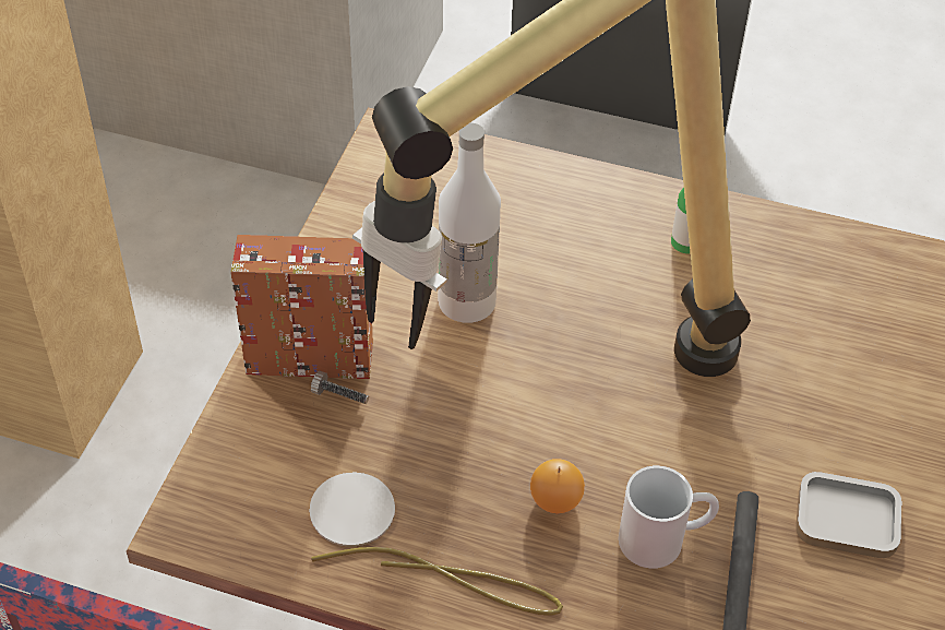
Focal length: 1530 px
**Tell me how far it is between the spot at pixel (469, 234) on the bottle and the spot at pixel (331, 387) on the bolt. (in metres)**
0.26 m.

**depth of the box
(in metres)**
1.82 m.

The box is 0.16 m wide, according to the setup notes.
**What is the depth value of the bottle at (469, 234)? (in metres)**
1.91 m.

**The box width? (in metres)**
0.16 m.

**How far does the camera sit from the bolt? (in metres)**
1.95 m.

